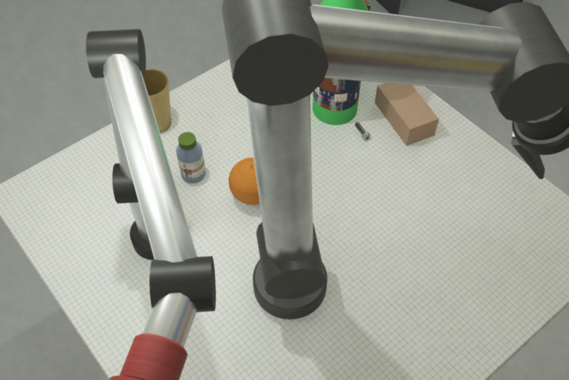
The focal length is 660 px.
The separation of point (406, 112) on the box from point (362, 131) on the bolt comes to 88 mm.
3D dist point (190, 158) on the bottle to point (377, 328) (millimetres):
422
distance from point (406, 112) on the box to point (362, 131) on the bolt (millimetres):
88
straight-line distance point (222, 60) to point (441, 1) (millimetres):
862
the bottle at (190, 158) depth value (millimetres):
1129
